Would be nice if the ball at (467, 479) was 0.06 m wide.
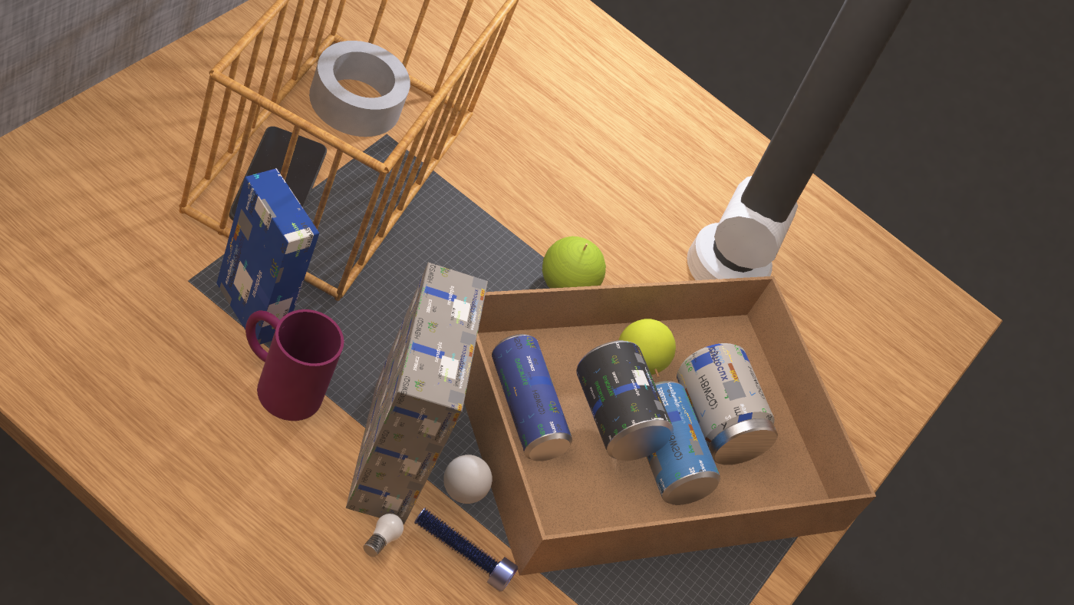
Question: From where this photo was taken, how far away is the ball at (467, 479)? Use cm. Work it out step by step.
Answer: Actual span: about 4.8 cm
Edge pixels: (443, 479), (491, 479)
Apparent span = 491 - 443 = 48 px
Focal length: about 1570 px
Distance = focal length * actual span / apparent span = 1570 * 4.8 / 48 = 157.0 cm
